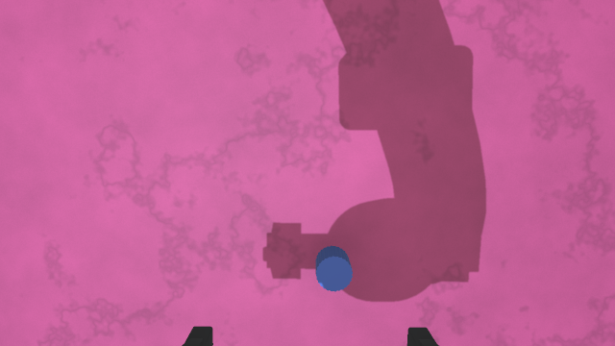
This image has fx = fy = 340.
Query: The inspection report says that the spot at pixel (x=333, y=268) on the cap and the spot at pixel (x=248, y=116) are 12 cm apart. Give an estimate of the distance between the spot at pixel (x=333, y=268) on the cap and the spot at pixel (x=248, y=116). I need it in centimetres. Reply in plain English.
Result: Straight line: 12 cm.
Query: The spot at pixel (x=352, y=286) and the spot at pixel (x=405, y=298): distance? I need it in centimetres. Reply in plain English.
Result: It comes to 4 cm.
